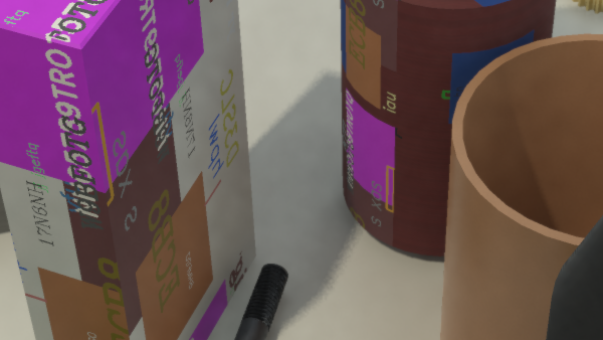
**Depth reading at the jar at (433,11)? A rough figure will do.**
46 centimetres

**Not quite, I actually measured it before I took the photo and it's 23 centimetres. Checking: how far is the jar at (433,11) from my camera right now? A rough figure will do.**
23 centimetres

